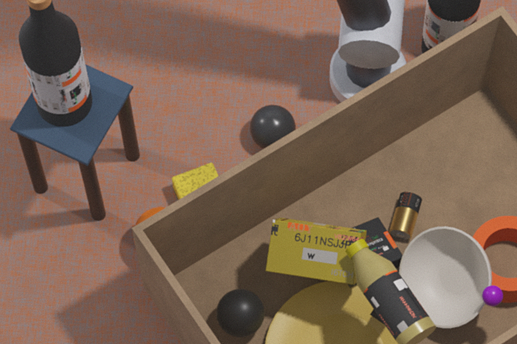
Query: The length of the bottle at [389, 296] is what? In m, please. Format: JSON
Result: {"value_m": 0.16}
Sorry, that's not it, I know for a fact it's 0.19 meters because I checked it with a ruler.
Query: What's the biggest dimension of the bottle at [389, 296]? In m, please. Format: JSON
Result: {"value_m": 0.19}
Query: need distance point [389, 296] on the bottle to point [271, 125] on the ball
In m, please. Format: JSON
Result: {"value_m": 0.42}
